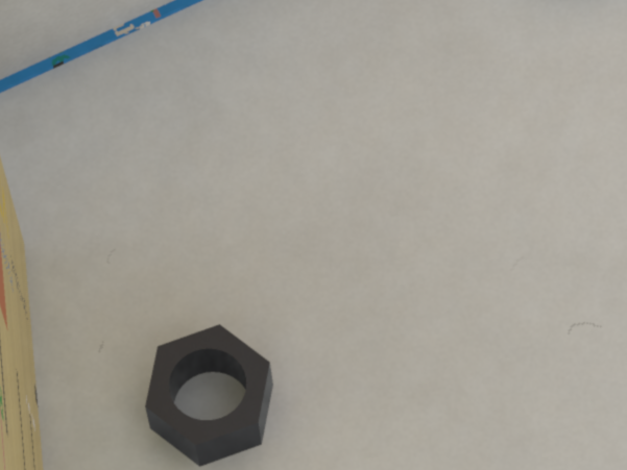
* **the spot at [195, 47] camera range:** 55.8 centimetres
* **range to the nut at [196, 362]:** 53.2 centimetres
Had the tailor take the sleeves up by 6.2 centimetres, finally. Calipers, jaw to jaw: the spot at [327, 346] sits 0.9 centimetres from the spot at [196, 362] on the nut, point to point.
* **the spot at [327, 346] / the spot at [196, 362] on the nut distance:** 0.9 centimetres
